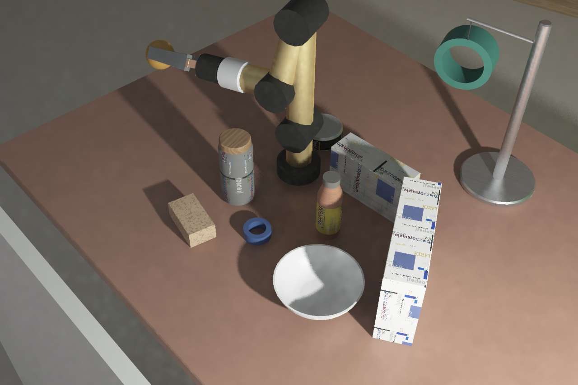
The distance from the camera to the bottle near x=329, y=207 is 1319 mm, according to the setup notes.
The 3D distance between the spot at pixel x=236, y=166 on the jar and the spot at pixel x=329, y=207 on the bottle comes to 199 mm.
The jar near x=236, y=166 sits 1362 mm from the camera.
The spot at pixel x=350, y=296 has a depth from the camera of 1272 mm.
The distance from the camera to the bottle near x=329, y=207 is 1319 mm.
